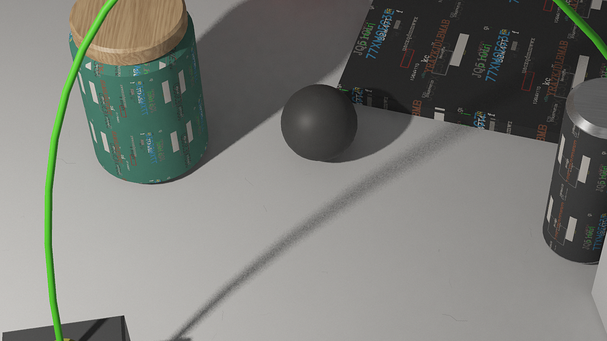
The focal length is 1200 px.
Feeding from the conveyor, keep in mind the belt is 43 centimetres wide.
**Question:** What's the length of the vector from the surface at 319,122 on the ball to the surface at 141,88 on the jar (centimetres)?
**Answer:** 13 centimetres

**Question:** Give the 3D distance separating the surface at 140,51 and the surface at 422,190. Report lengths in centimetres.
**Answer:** 23 centimetres

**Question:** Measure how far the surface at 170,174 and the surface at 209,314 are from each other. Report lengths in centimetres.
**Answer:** 12 centimetres

